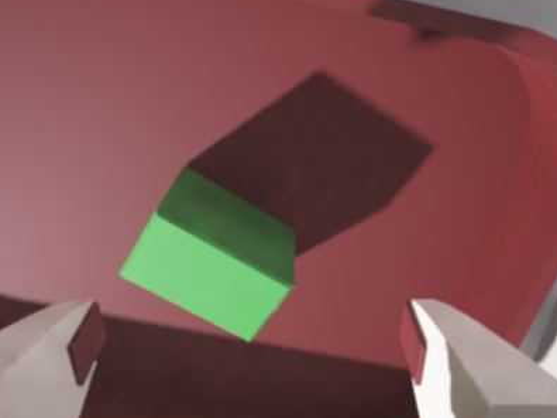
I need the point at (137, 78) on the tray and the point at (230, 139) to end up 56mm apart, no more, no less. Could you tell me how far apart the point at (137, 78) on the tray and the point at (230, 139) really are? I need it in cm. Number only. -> 4.4
